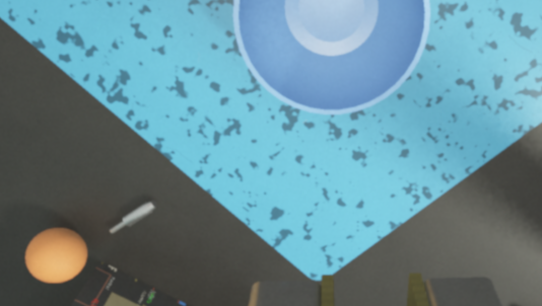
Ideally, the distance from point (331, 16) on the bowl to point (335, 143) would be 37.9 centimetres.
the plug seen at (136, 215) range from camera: 40.4 centimetres.
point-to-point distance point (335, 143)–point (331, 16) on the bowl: 9.2 centimetres.
